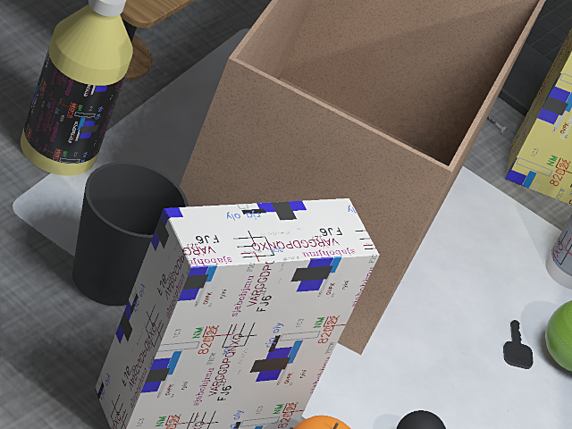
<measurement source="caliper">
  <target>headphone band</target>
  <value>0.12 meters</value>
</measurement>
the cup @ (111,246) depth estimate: 1.73 meters
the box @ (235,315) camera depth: 1.6 meters
